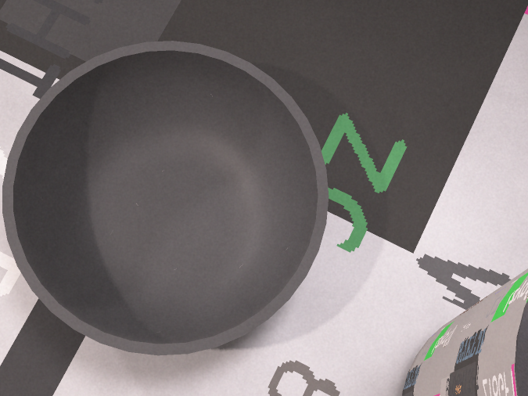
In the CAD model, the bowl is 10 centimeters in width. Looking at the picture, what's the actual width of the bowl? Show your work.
True size ≈ 10.0 cm (your figure)
There's nothing to calculate: the width is 10.0 cm.
